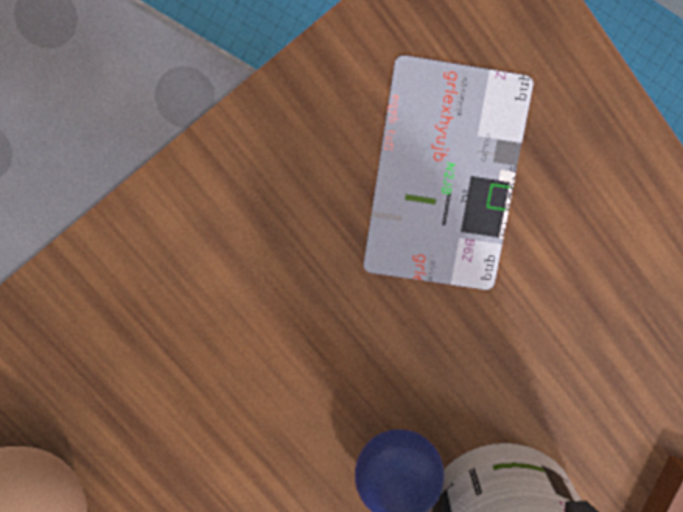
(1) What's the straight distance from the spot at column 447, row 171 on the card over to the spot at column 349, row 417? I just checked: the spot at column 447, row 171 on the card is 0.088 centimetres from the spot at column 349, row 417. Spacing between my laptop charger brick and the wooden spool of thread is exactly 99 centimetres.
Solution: I think there's been a mix-up: it looks like 11.2 centimetres, not 0.088 centimetres.
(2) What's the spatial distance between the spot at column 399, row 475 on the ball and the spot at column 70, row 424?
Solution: 14.2 centimetres
